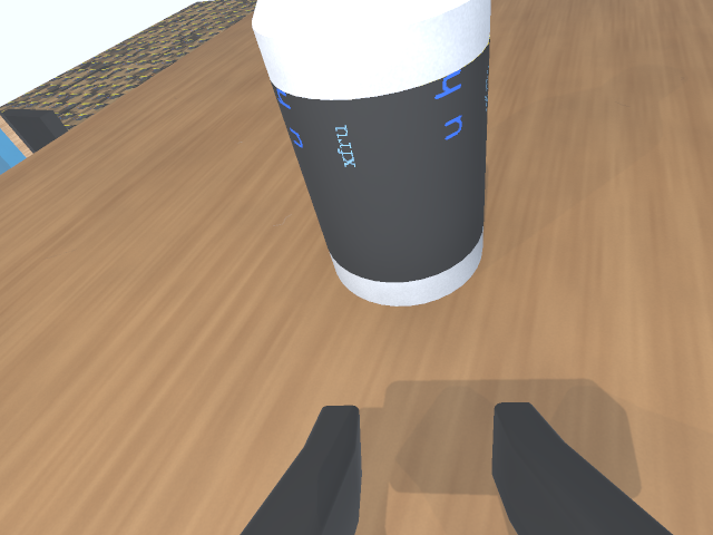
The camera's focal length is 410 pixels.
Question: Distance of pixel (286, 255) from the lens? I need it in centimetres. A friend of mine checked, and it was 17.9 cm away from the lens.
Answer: 17.9

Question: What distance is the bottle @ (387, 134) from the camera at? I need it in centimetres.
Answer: 9.9

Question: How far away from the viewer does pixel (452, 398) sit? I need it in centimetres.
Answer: 12.1

